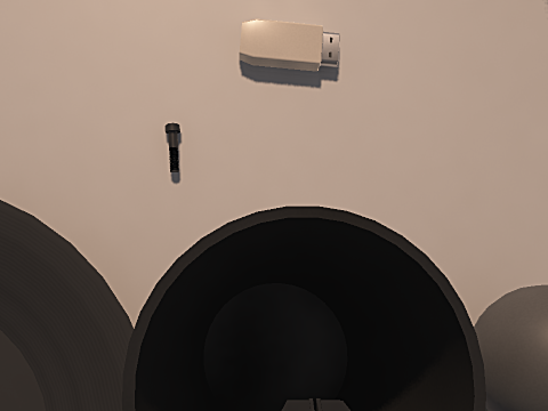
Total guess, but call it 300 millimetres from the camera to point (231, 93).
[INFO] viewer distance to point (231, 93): 263 millimetres
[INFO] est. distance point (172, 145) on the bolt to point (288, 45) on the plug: 64 millimetres
